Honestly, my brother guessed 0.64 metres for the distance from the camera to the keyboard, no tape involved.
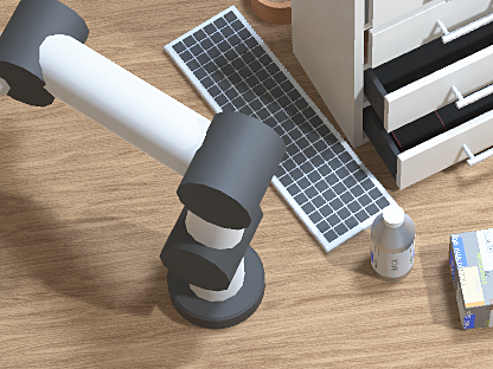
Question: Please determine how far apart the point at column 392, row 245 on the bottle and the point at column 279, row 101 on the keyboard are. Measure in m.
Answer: approximately 0.35 metres

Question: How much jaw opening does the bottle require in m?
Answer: approximately 0.06 metres

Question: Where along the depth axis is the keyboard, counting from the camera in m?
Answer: approximately 3.83 metres

